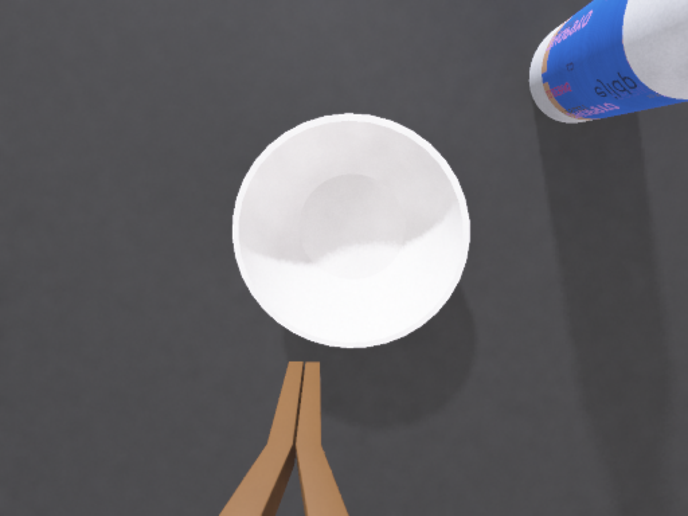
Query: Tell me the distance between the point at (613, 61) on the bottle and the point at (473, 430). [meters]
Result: 0.214 m
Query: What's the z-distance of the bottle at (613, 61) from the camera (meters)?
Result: 0.131 m
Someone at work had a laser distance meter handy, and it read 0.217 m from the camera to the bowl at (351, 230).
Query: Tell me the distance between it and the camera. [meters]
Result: 0.217 m
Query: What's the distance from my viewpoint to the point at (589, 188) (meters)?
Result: 0.206 m
